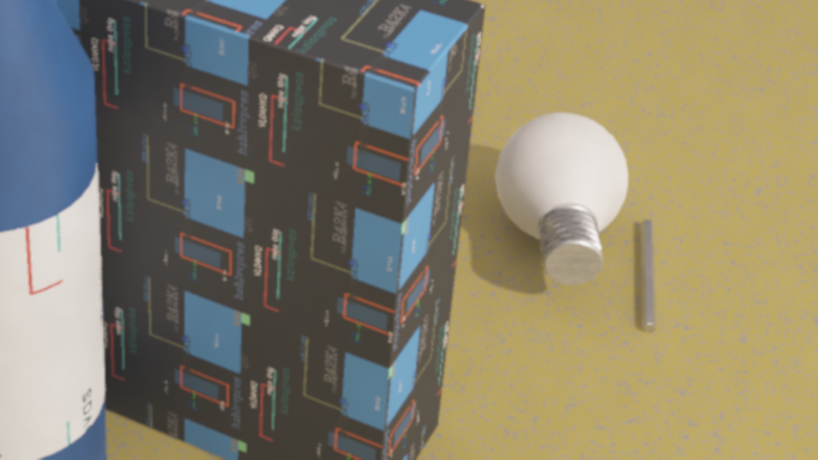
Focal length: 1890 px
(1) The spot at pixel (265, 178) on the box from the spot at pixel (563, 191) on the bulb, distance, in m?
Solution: 0.211 m.
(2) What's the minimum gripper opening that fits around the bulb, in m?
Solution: 0.055 m.
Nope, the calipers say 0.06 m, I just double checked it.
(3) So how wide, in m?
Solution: 0.06 m.
